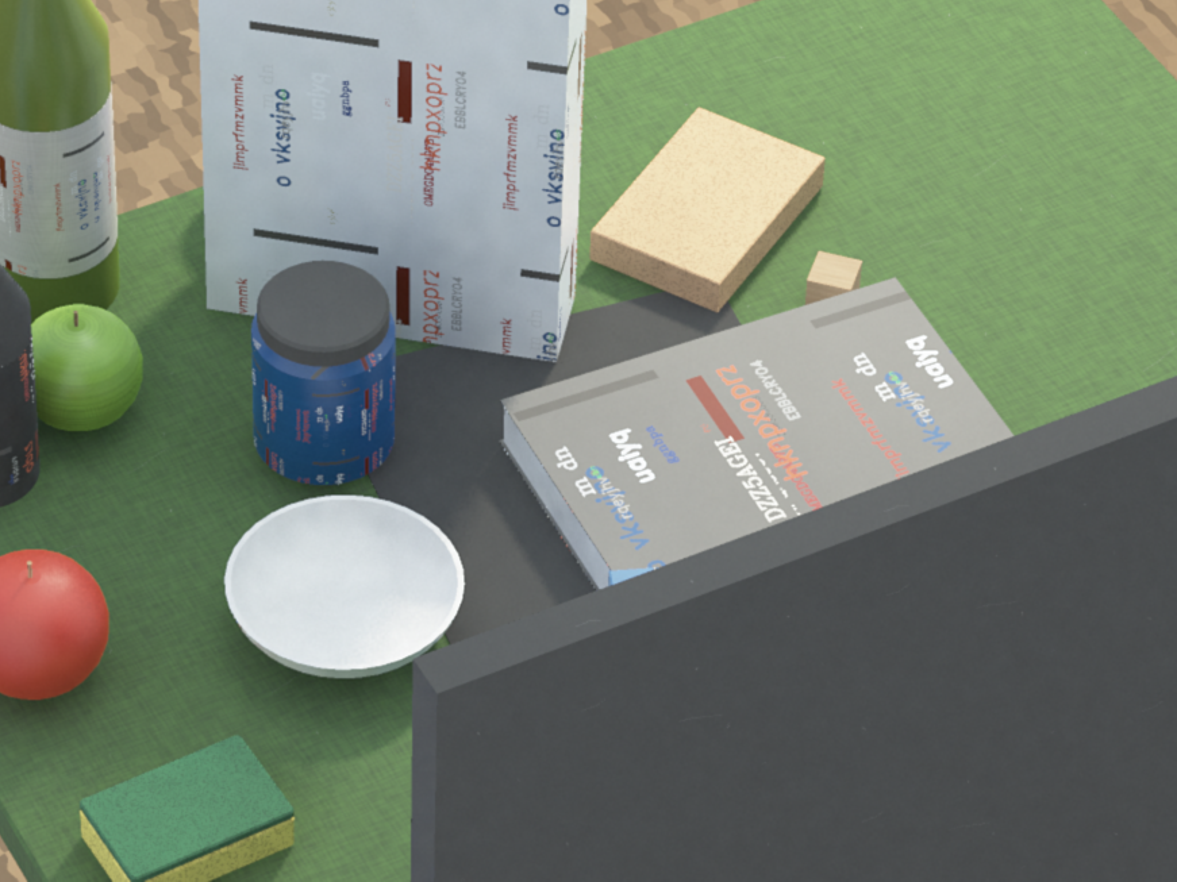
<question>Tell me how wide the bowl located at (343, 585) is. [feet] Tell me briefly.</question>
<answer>I'd put it at 0.4 feet.</answer>
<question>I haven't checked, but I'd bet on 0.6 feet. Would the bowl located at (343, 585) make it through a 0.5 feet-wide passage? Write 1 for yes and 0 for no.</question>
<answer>1</answer>
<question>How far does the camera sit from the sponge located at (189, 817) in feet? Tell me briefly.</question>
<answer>Around 8.6 feet.</answer>
